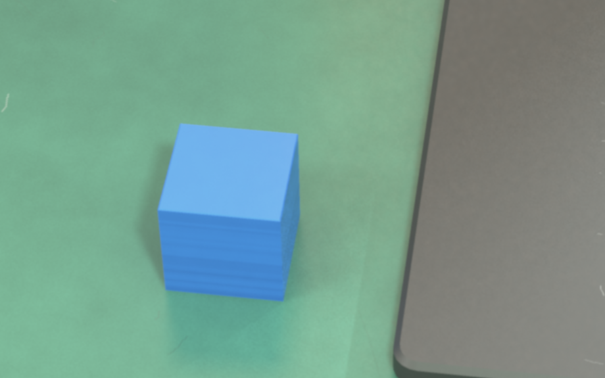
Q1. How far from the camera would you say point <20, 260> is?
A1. About 26.3 inches

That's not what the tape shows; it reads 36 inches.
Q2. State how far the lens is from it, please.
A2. 36 inches

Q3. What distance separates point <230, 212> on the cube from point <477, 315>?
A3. About 4.5 inches

